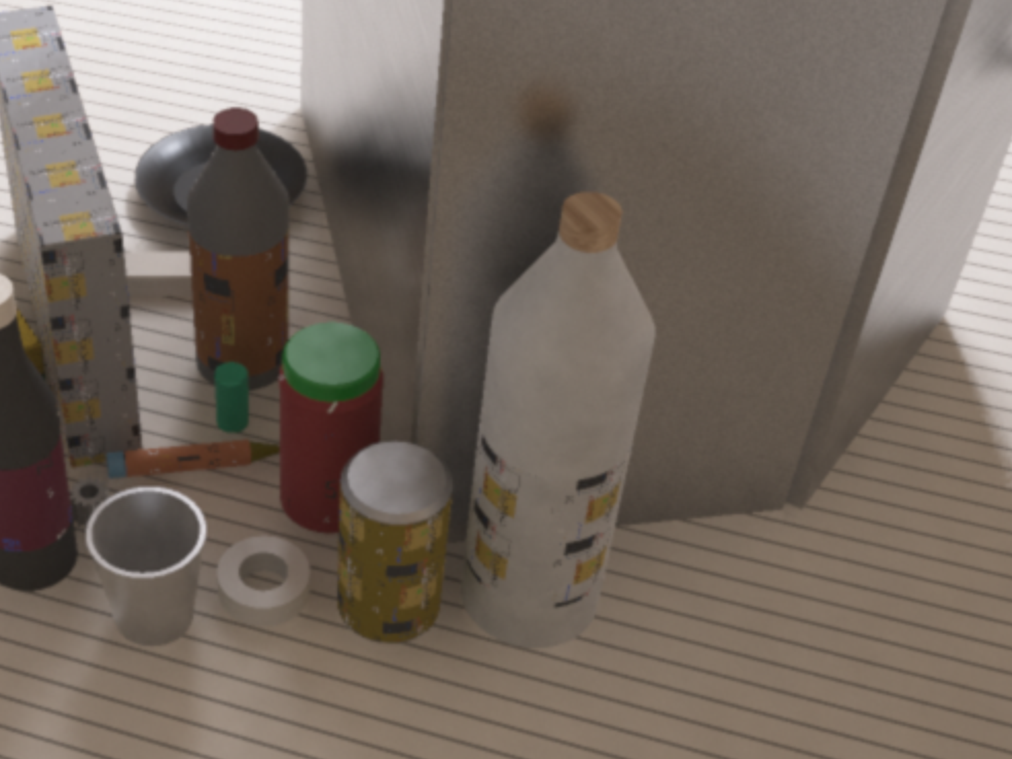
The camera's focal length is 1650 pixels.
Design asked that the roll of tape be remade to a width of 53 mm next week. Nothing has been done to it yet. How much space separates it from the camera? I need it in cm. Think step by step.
Physical size ~ 5.8 cm
Endpoints: (219, 582), (309, 582)
Size in the image = 309 - 219 = 90 px
Depth = focal length * physical size / size in the image = 1650 * 5.8 / 90 = 106.3 cm
